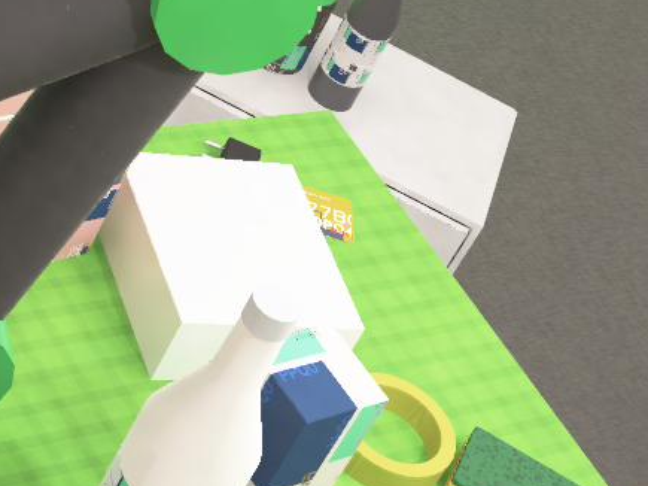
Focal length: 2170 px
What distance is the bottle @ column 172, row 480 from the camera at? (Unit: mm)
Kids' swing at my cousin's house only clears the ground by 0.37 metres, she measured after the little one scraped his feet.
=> 1246 millimetres.
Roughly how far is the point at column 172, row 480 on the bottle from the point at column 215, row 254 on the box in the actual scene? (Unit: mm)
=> 364 millimetres.
